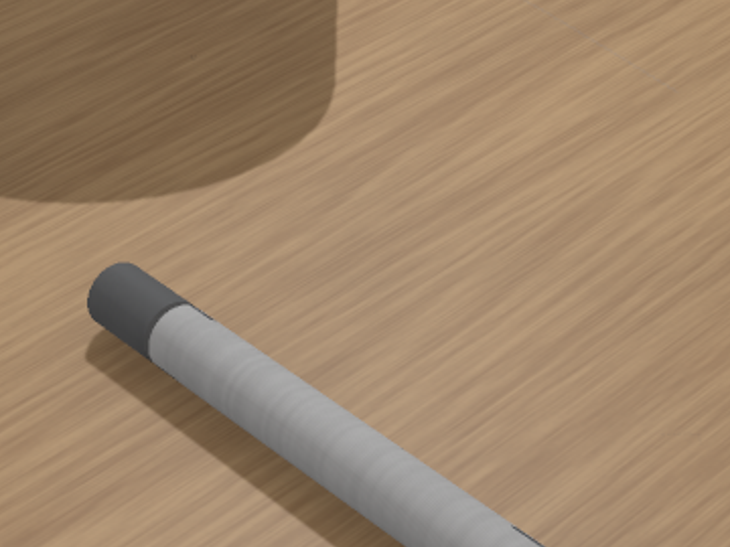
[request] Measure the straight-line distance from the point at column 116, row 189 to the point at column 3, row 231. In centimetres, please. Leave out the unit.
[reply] 1.8
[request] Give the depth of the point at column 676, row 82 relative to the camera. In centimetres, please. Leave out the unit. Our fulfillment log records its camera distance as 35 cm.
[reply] 35
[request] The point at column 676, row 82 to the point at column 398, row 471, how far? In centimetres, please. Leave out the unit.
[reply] 11.4
